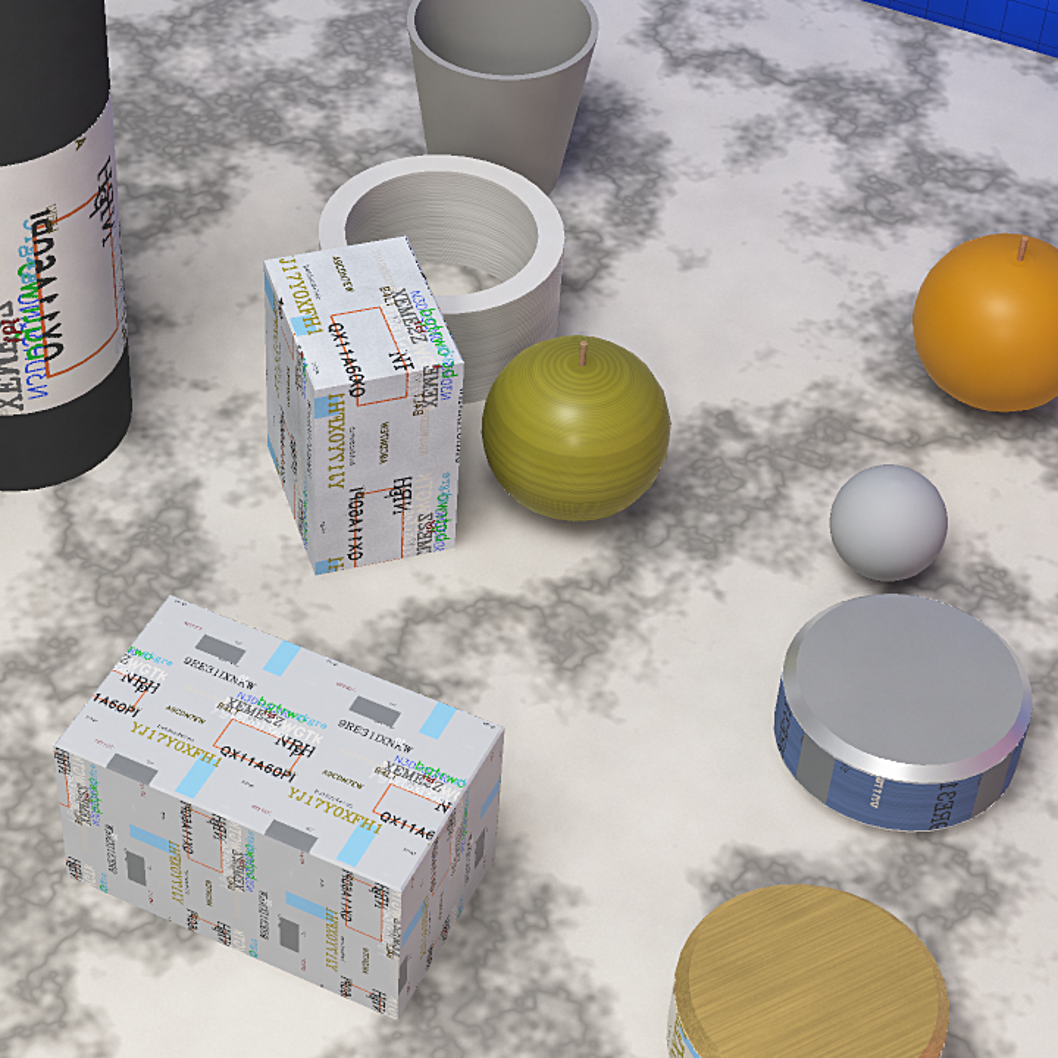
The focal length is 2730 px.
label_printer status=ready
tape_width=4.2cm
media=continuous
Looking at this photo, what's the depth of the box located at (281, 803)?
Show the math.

True span ≈ 9.9 cm
Opposite edges: (213, 940), (335, 660)
Span in the image = √((335 − 213)² + (940 − 660)²) = 305 px
Depth = focal length × true span / span in the image = 2730 × 9.9 / 305 = 88.6 cm
